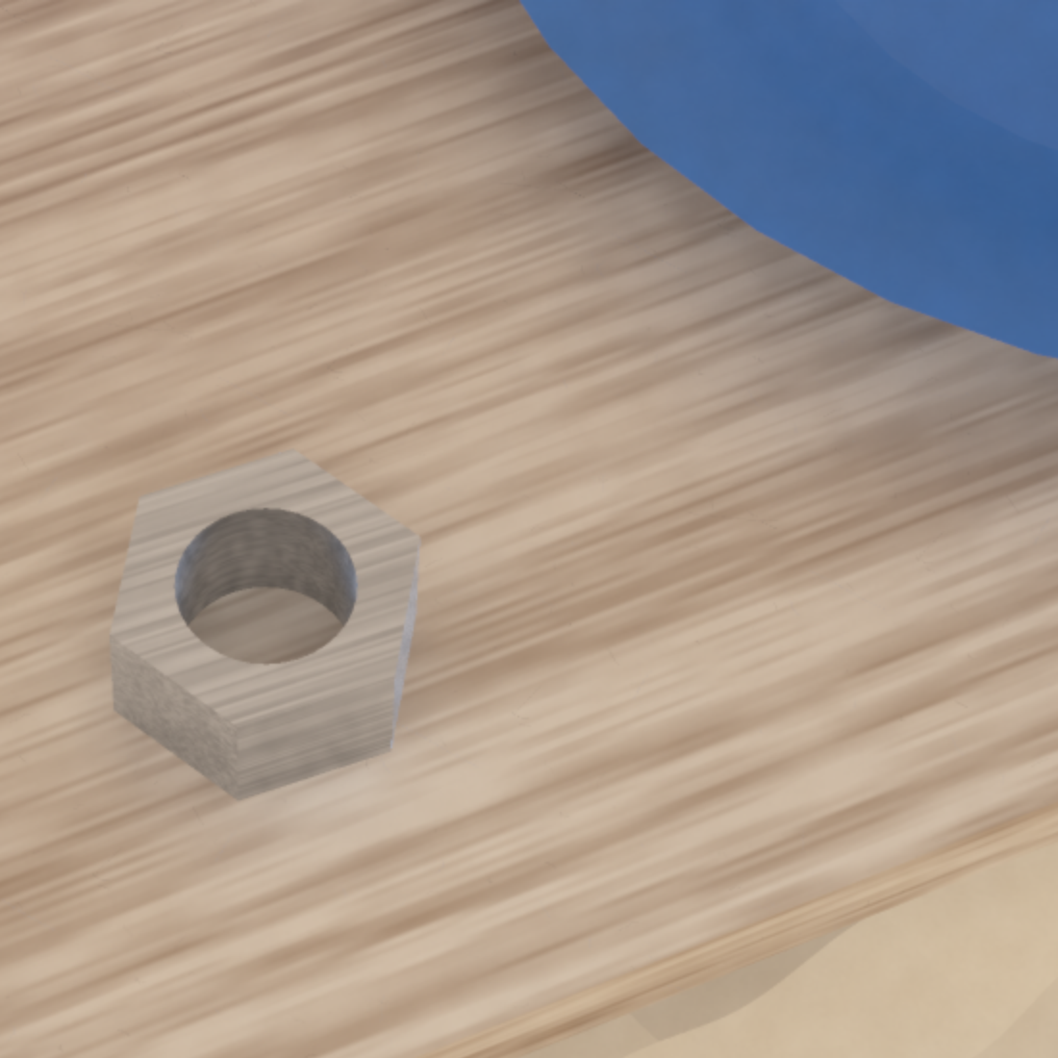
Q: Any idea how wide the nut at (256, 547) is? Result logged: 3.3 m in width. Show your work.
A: 3.3 m can't be right, so I'll go by the picture.
Distance ~ 54.0 cm
Edges: (118, 597), (408, 650)
Apparent size = sqrt((408 - 118)**2 + (650 - 597)**2) = 295 px
Focal length ~ 4850 px
Physical size = distance * apparent size / focal length = 54.0 * 295 / 4850 = 3.3 cm
